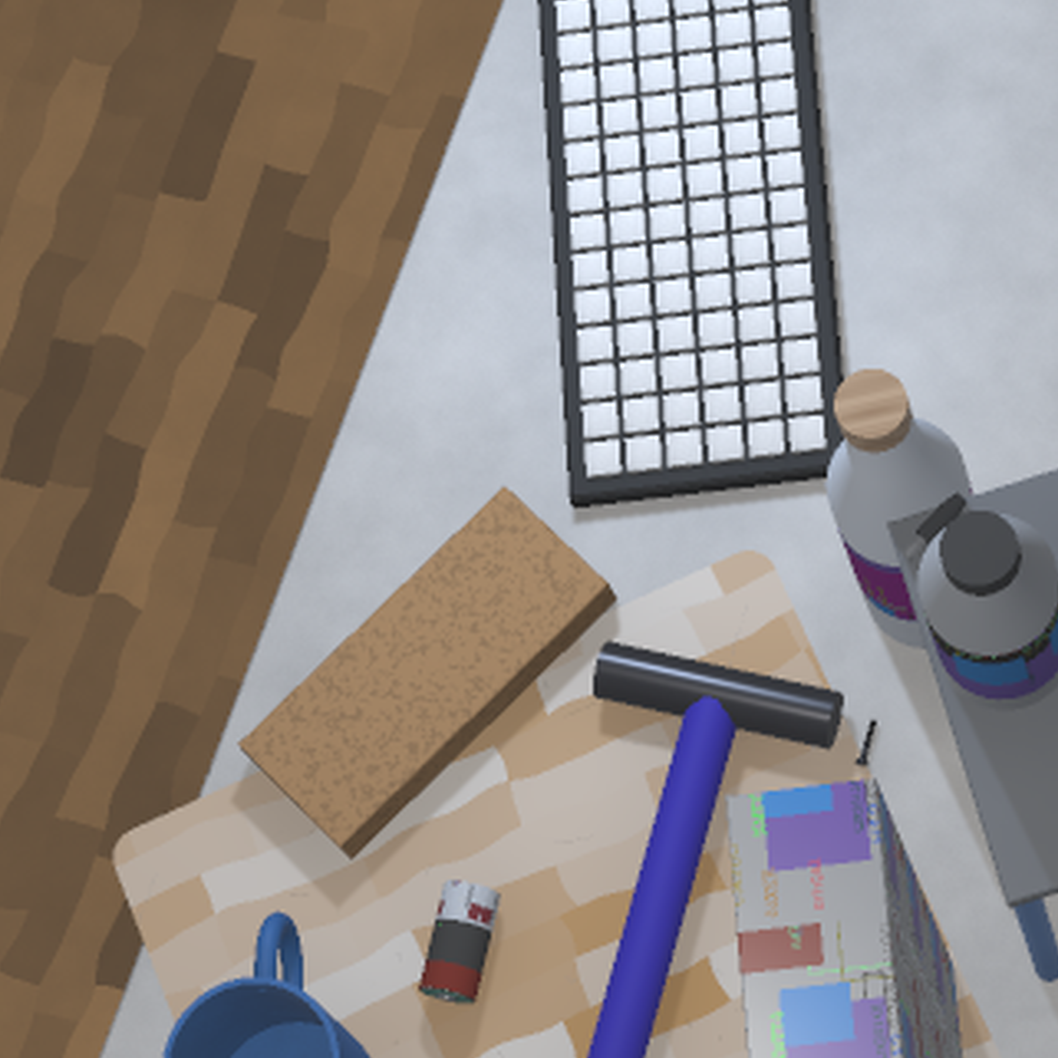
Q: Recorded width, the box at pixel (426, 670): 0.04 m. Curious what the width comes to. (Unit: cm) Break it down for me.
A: Physical size ~ 4.0 cm, as given
No estimate is needed, so the answer is 4.0 cm.
